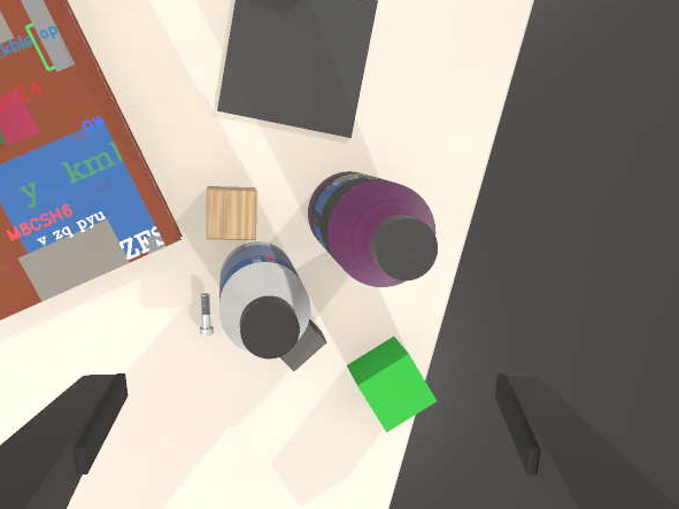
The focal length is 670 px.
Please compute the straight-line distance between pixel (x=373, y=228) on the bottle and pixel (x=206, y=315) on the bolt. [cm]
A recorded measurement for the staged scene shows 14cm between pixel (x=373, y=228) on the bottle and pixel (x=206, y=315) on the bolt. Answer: 14cm, going by the figure you gave.
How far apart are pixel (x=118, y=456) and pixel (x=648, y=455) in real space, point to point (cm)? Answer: 128.1cm
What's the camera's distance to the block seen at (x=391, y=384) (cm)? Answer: That's 37cm.
